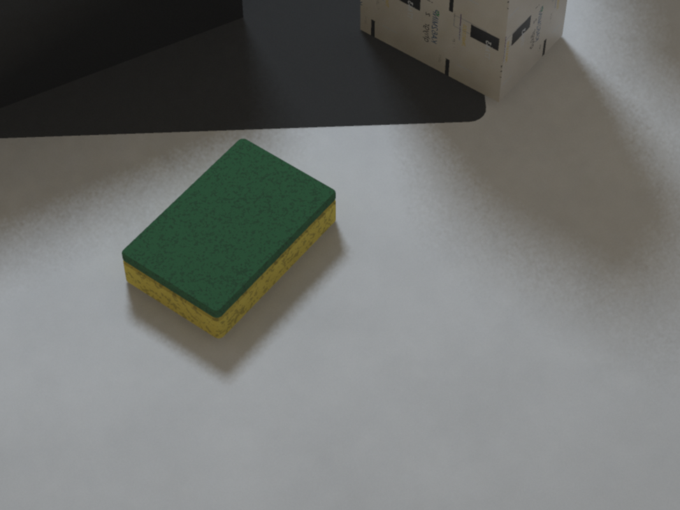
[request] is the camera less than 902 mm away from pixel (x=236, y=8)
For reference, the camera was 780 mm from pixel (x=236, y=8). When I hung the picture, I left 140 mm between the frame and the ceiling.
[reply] Yes
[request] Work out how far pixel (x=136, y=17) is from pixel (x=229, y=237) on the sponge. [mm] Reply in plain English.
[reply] It comes to 130 mm.
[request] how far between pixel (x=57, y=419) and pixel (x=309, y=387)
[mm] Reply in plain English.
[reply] Straight line: 98 mm.
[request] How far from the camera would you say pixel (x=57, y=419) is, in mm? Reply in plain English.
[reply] It's 652 mm away.
